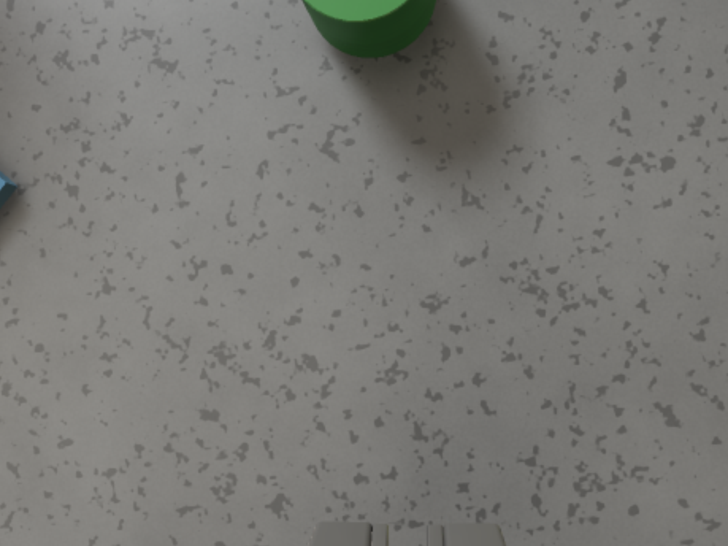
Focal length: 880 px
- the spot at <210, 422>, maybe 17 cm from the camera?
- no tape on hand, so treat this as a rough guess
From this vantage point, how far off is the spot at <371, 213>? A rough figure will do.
23 cm.
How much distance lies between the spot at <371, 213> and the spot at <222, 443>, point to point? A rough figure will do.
7 cm.
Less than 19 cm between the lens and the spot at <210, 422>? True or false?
False.
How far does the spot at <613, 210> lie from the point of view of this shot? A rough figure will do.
22 cm.
